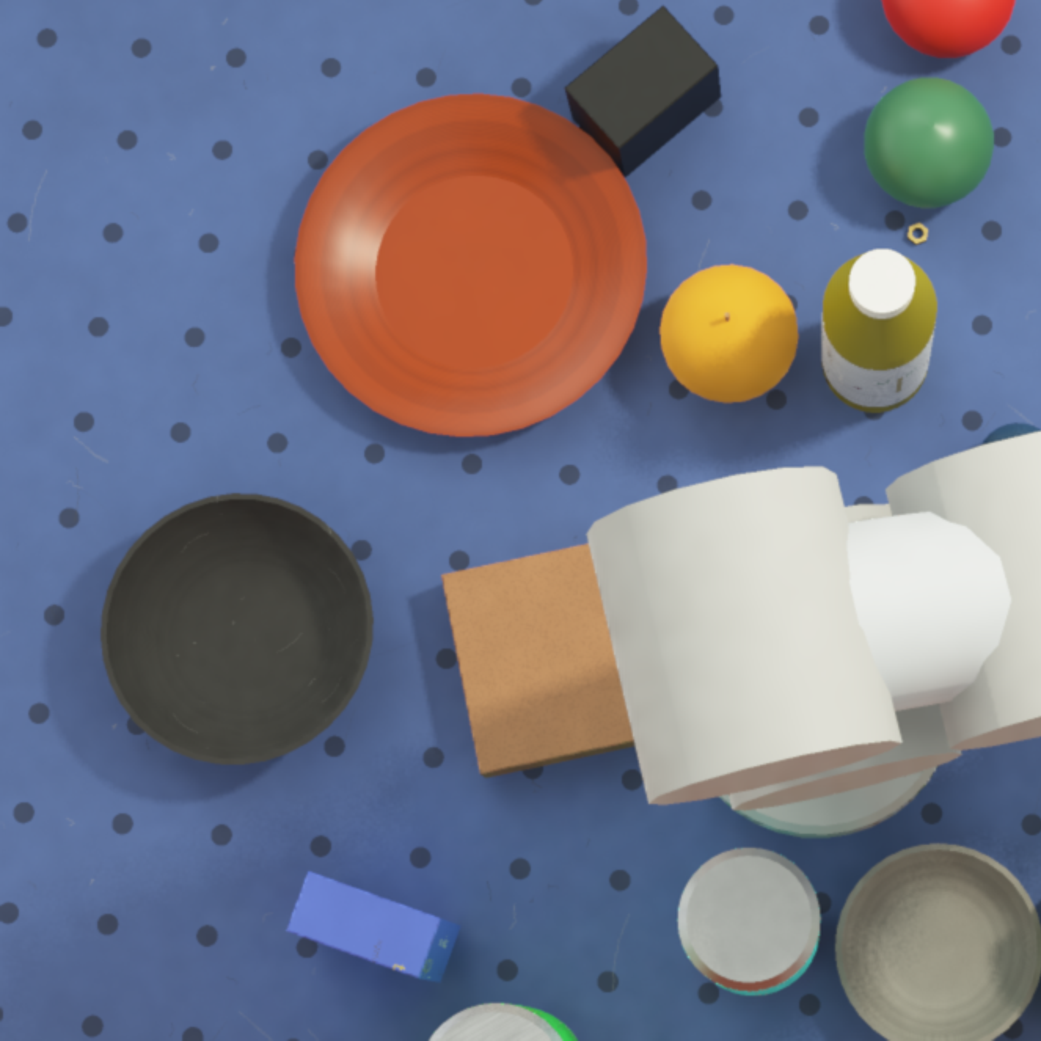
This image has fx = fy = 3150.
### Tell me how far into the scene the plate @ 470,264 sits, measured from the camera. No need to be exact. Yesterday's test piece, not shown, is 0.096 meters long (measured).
about 1.6 meters

